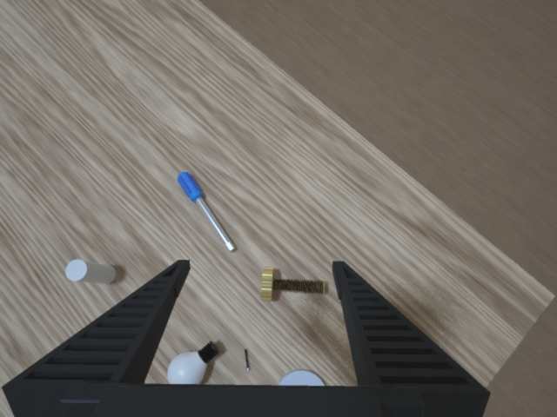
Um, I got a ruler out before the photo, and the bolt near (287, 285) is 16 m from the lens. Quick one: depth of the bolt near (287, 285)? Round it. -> Roughly 0.4 m. The 16 m figure must have the wrong number or unit.
